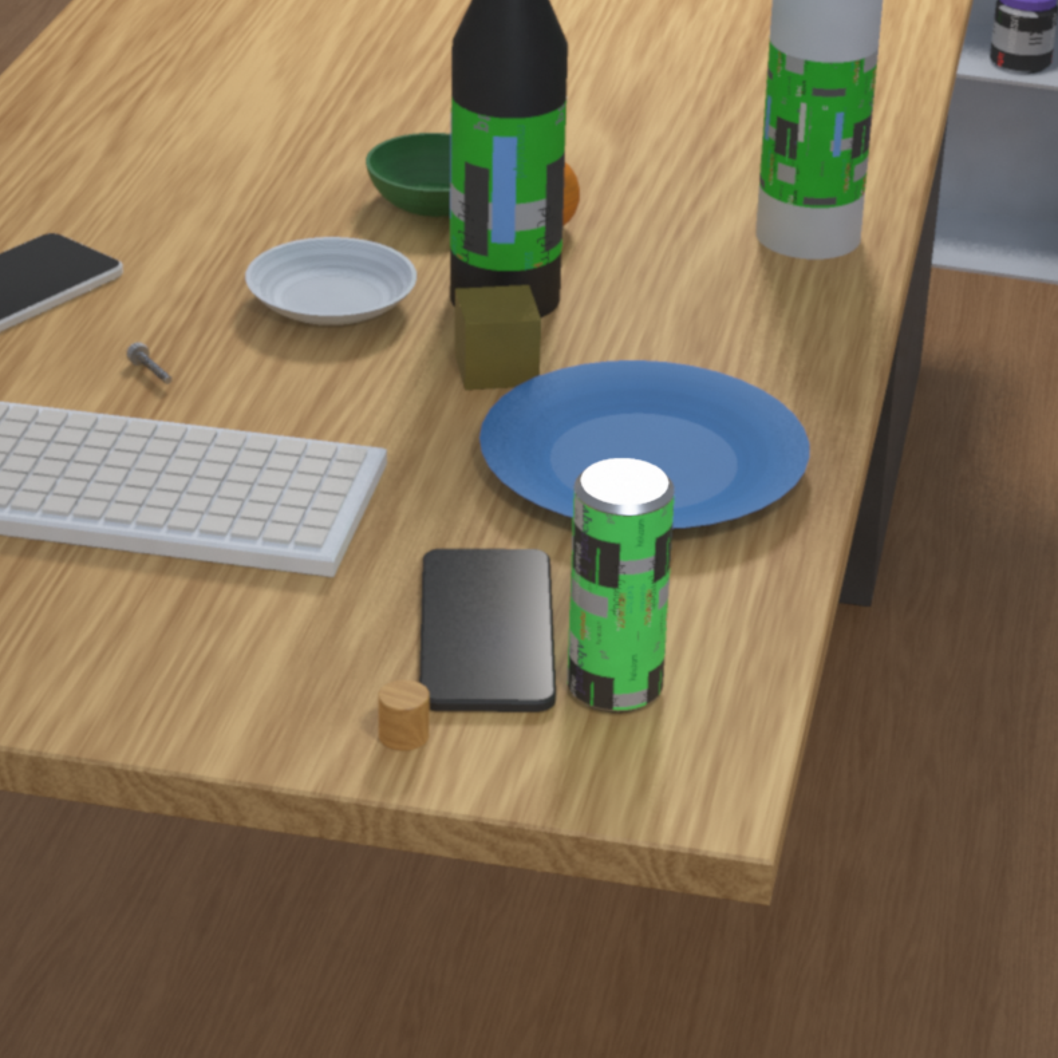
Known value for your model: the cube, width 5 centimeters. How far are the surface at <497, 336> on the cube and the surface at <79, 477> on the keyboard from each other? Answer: 27 centimeters
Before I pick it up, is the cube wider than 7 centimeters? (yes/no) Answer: No
